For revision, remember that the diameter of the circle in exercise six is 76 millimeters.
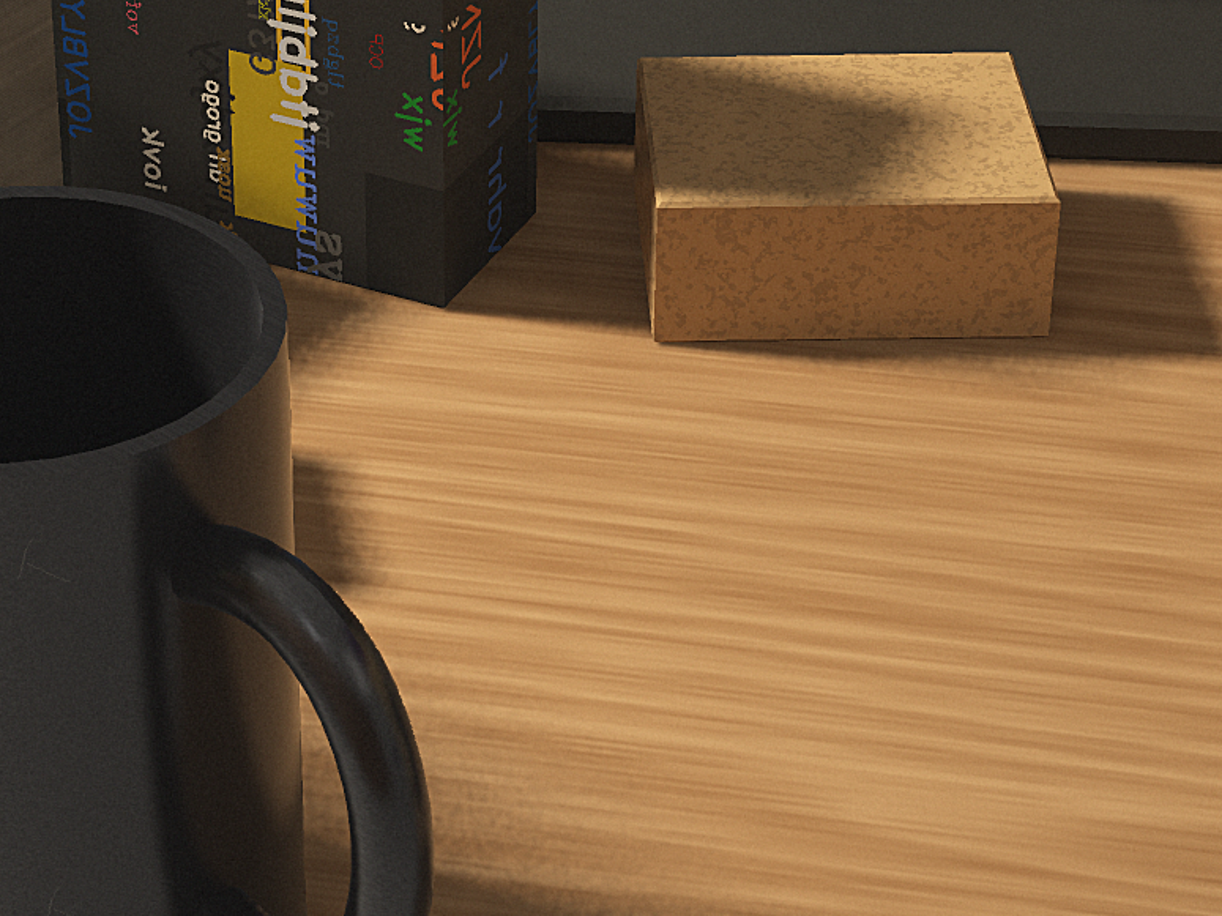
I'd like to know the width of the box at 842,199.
72 millimeters.
